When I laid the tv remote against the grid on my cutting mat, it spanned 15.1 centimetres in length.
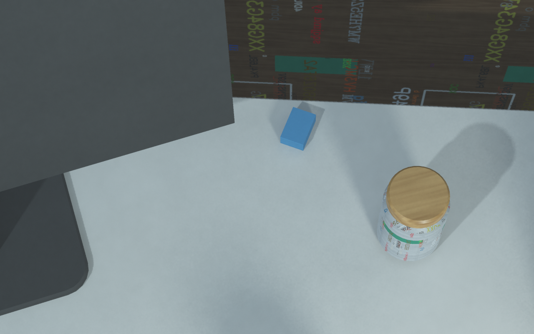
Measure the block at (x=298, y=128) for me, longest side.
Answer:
3.8 centimetres
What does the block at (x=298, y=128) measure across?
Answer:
2.6 centimetres
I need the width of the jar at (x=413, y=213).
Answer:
5.9 centimetres
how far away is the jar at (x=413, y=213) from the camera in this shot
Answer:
101 centimetres
